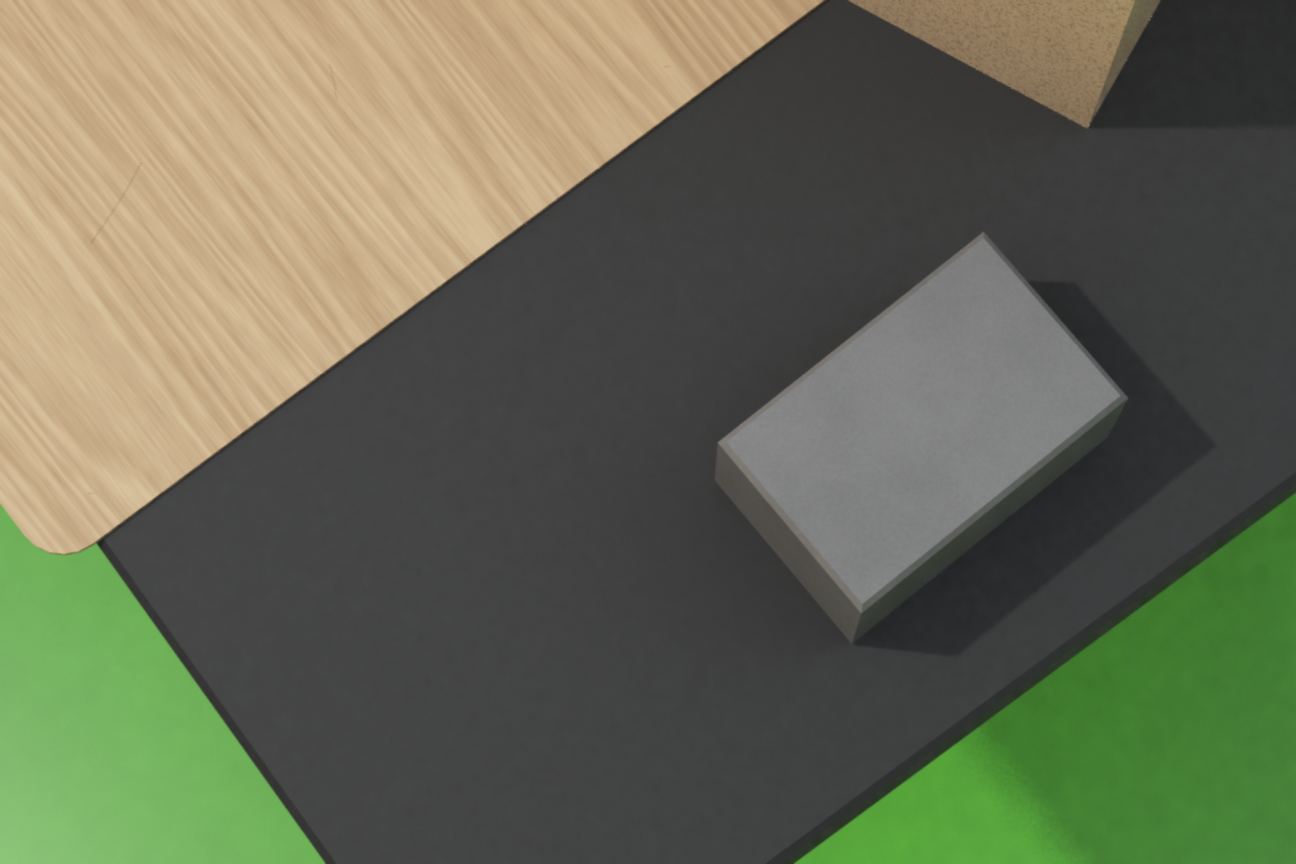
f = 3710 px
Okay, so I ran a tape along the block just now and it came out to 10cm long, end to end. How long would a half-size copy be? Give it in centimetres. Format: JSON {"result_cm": 5}
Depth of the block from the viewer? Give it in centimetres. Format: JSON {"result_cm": 98.6}
